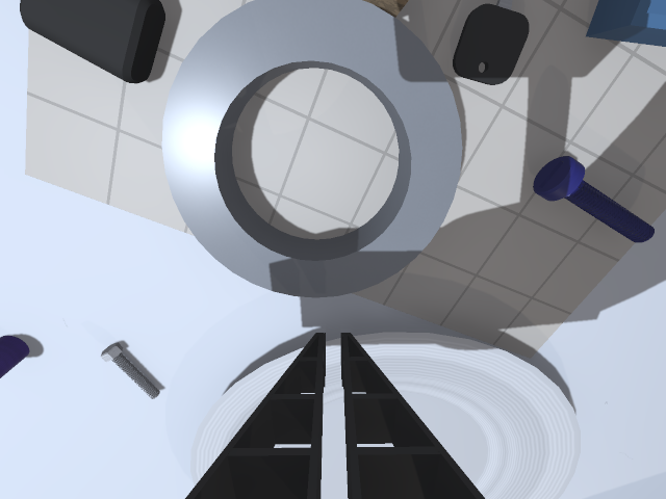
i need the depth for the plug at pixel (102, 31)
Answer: The plug at pixel (102, 31) sits about 108 millimeters away.
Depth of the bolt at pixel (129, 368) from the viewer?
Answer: 188 millimeters, roughly.
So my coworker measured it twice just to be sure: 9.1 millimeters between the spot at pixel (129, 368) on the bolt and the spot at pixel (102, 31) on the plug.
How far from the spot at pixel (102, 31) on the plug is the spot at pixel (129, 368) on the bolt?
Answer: About 171 millimeters, going by the photo. Is 9.1 millimeters a typo?
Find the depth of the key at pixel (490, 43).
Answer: It's 123 millimeters away.
